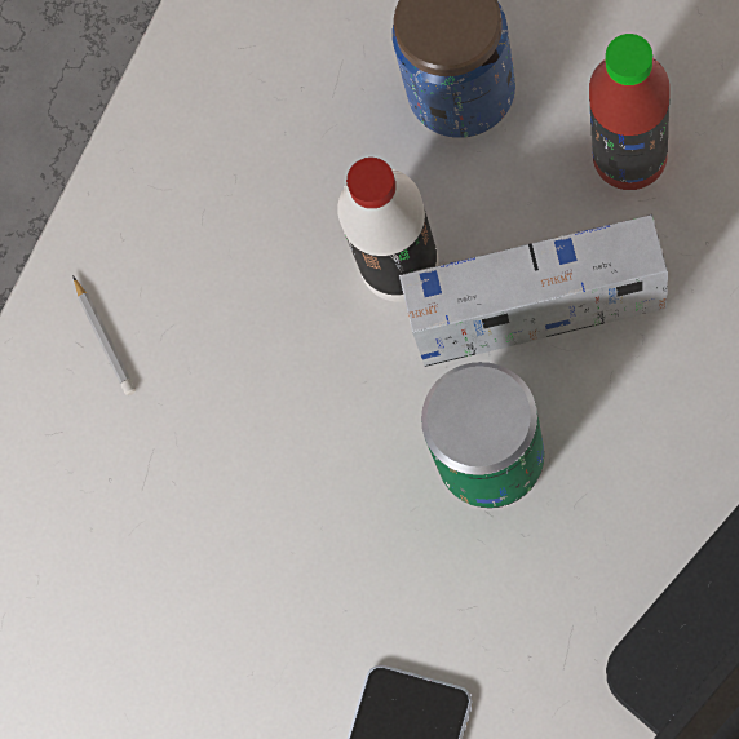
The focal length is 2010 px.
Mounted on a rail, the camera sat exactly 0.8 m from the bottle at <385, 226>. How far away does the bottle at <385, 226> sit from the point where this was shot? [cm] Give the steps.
Distance ≈ 80.0 cm, as given
Answer: 80.0 cm
